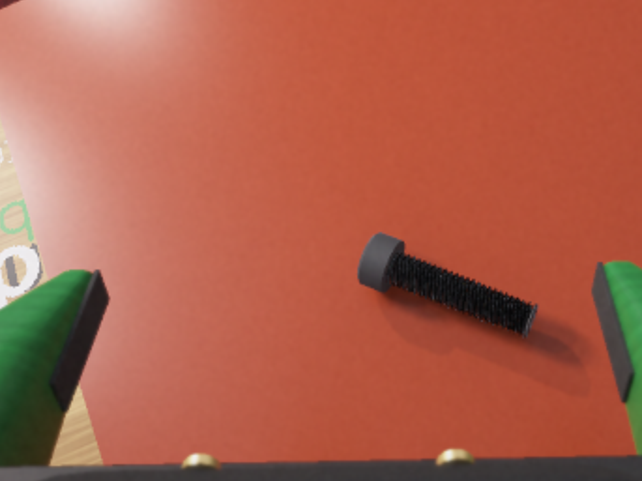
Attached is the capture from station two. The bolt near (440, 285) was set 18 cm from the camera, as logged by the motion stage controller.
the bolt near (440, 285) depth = 18 cm
